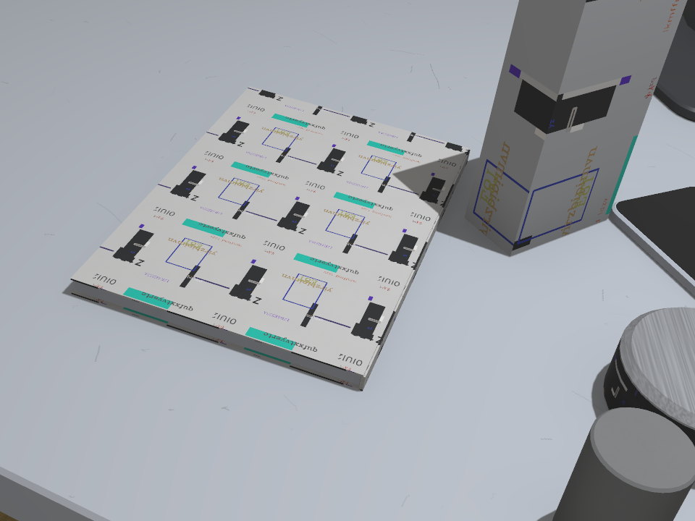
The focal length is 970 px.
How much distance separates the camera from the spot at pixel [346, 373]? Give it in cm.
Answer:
44.9
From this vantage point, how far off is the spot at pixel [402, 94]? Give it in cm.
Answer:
67.8
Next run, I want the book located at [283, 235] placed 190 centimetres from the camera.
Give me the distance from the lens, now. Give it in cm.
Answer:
51.8
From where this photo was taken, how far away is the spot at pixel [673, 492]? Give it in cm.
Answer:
35
